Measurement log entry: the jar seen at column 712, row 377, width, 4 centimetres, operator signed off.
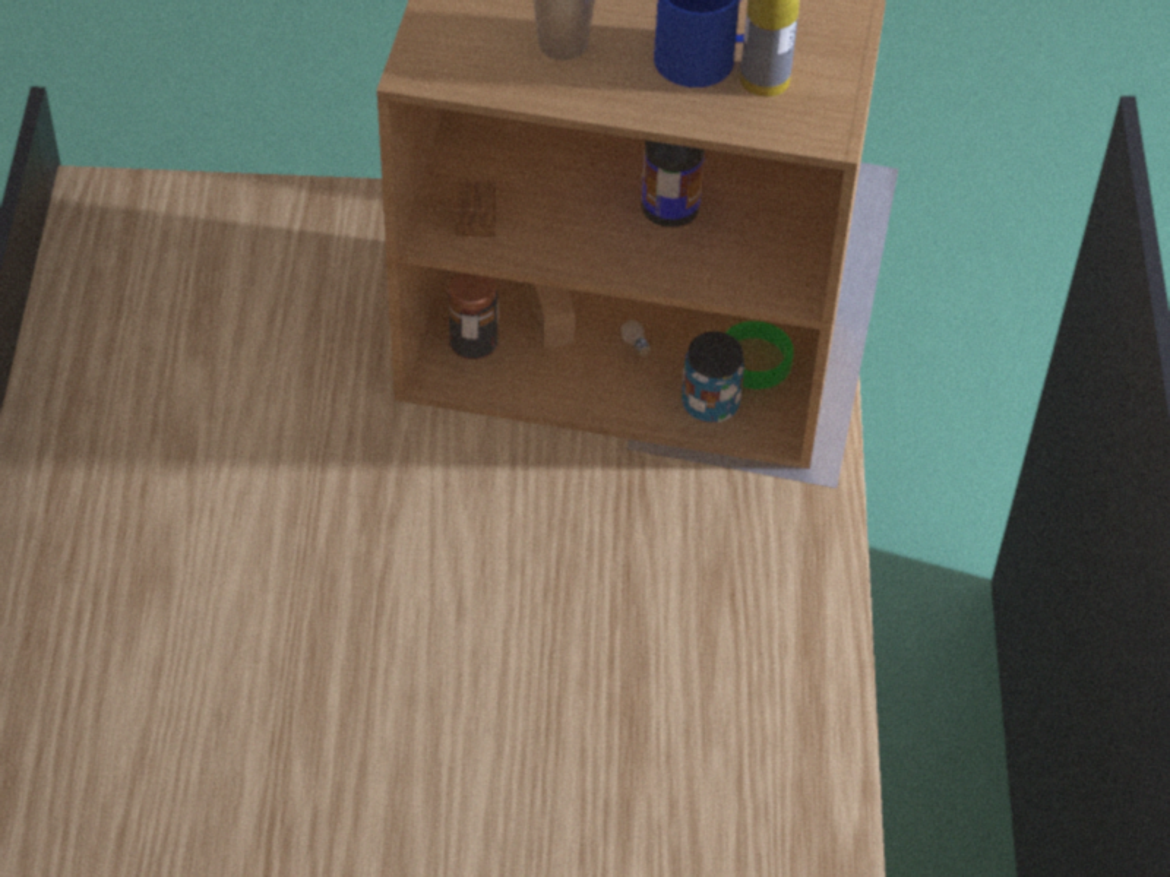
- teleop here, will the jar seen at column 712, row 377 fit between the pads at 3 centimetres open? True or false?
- false
